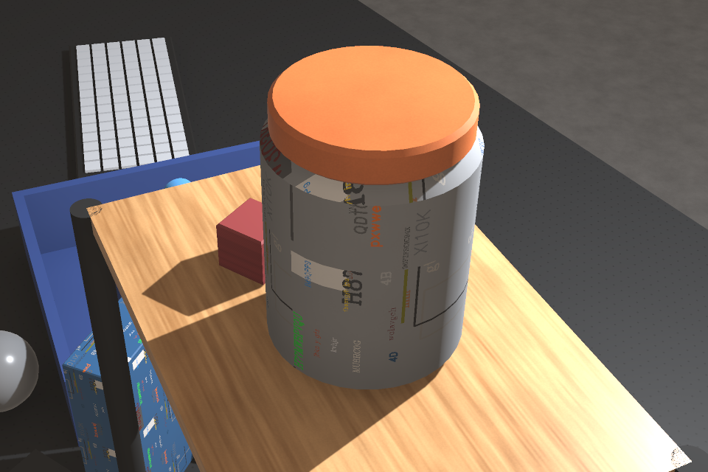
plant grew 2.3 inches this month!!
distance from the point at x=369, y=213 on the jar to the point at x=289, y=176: 1.3 inches.
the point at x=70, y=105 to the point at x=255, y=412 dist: 34.9 inches.
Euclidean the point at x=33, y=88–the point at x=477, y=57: 75.6 inches.
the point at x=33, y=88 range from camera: 49.4 inches.
